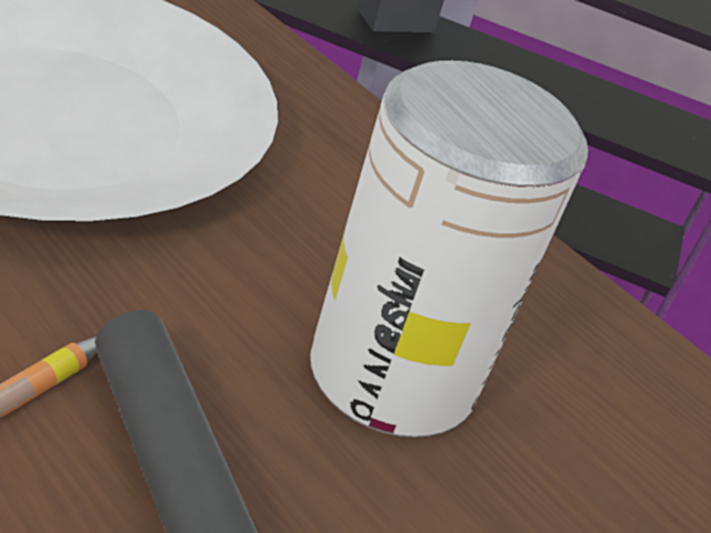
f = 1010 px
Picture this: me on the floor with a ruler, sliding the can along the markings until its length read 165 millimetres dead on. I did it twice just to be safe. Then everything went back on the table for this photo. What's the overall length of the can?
165 millimetres
